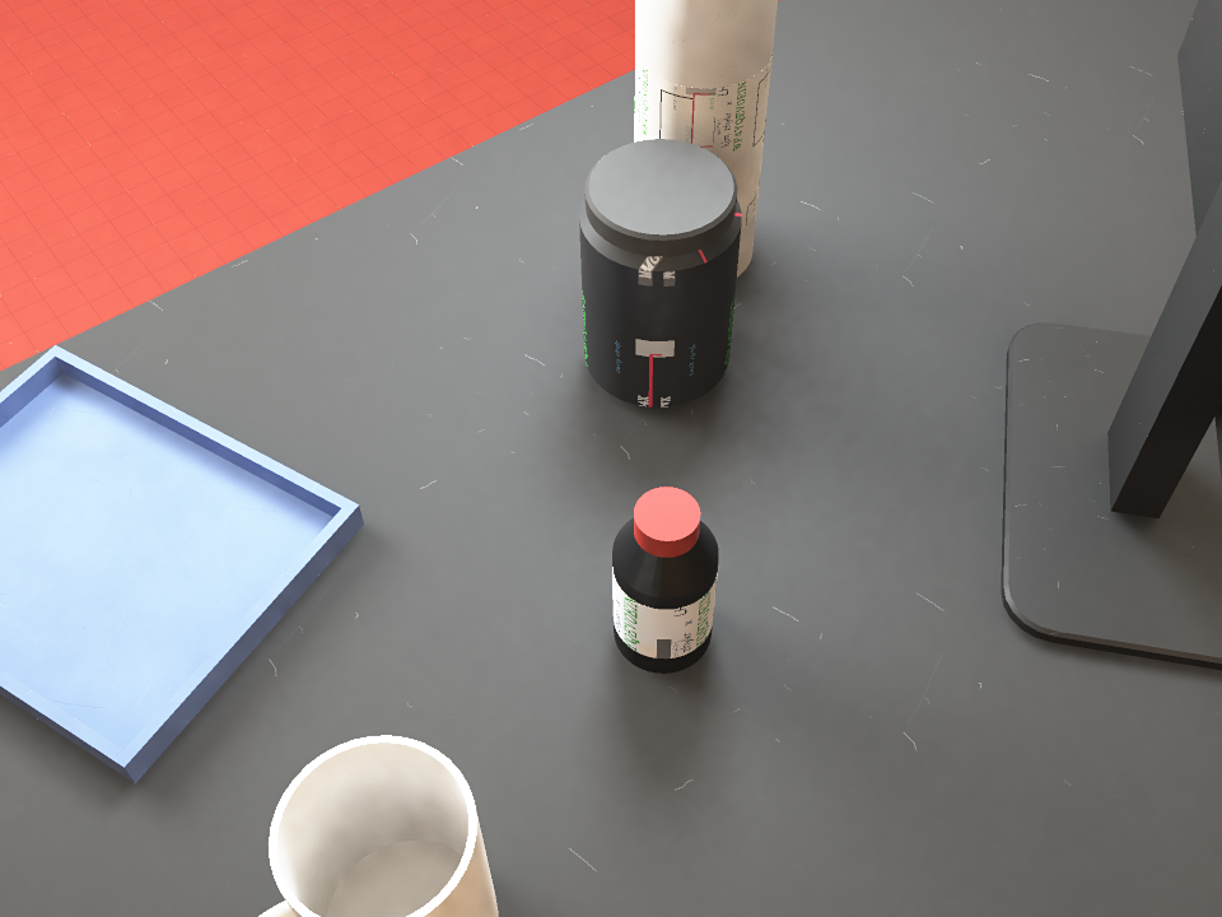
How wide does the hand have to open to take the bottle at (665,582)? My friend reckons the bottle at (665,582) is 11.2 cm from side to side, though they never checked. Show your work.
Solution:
Distance from the camera ≈ 60.8 cm
Opposite edges: (612, 580), (716, 580)
Size in the image = 716 - 612 = 104 px
Focal length ≈ 1320 px
Actual size = distance from the camera * size in the image / focal length = 60.8 * 104 / 1320 = 4.8 cm
